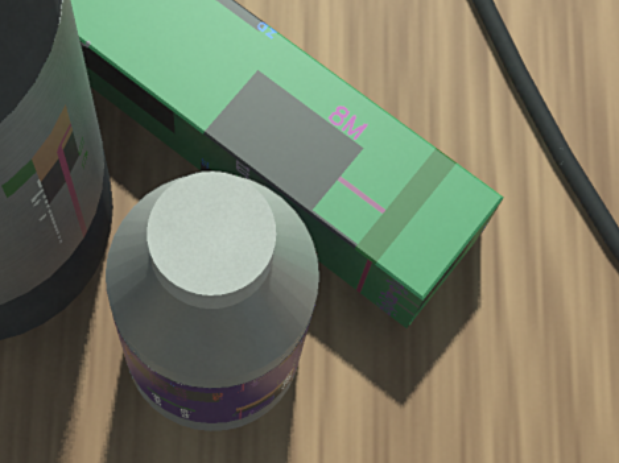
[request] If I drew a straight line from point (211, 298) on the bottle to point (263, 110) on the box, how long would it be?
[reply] 112 mm
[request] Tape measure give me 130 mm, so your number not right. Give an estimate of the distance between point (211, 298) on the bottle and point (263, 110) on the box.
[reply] 130 mm
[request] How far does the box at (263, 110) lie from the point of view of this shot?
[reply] 491 mm
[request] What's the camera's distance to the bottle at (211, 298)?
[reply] 376 mm
